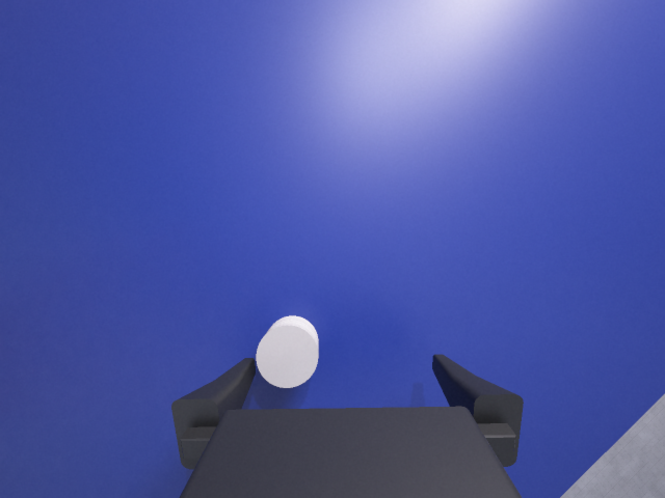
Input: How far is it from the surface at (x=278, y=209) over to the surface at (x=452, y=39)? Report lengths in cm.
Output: 16 centimetres
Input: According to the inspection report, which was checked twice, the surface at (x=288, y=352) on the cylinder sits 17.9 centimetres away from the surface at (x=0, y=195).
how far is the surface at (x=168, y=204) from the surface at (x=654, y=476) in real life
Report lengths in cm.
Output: 163.7 centimetres
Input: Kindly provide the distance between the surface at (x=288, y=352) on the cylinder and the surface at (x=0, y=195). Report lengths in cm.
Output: 17.9 centimetres
